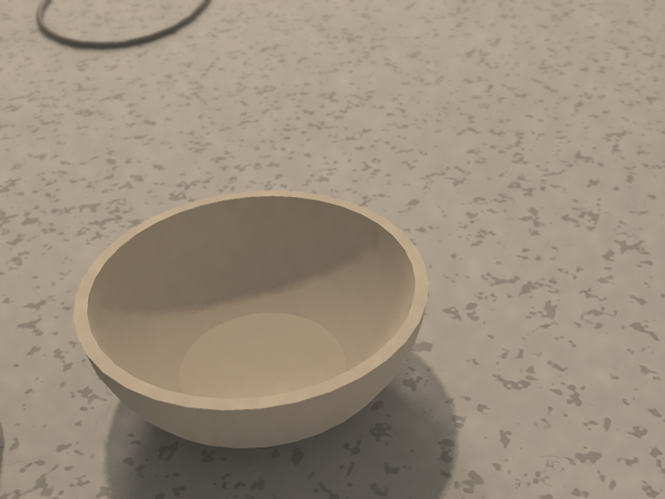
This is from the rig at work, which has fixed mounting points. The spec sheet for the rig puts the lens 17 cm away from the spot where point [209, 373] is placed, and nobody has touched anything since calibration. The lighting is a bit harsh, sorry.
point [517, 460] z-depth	15.2 cm
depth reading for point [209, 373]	17 cm
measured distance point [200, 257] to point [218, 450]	4.9 cm
